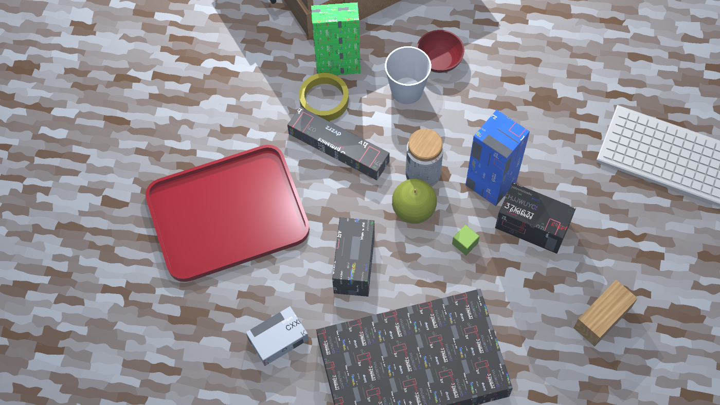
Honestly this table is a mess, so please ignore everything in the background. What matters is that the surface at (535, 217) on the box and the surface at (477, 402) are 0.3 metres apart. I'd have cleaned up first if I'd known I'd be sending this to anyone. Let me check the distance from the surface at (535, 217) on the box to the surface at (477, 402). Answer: That's given as 0.3 metres.
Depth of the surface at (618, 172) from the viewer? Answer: The depth is 1.77 metres.
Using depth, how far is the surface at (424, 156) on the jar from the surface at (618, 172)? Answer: It comes to 0.34 metres.
